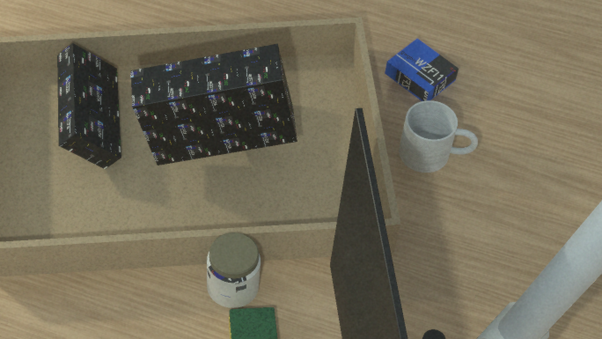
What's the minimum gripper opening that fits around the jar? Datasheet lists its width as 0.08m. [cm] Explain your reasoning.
Actual size ≈ 8.0 cm (from the question)
Answer: 8.0 cm
